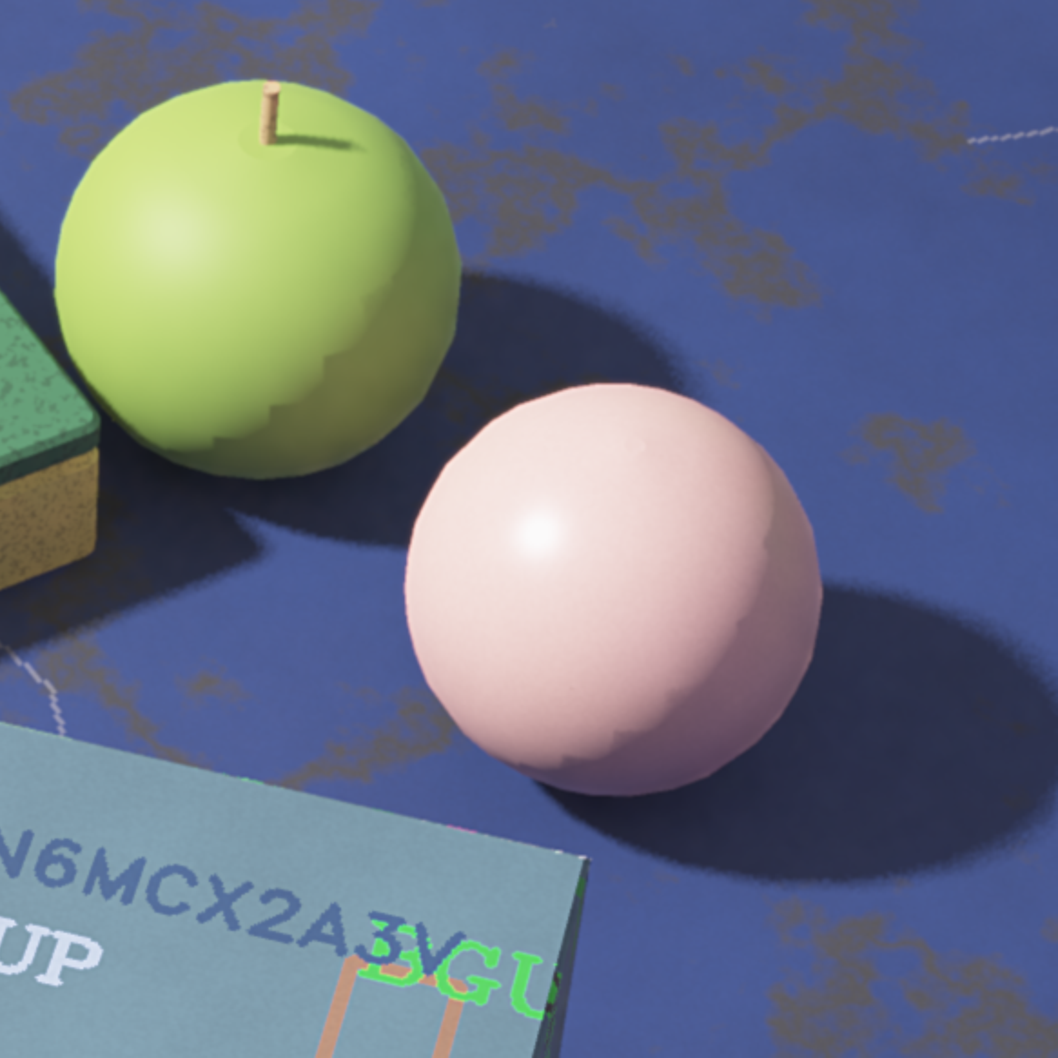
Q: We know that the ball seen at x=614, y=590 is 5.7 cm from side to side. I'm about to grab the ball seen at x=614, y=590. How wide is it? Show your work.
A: Physical size = 5.7 cm (from the question)
So the width is 5.7 cm.
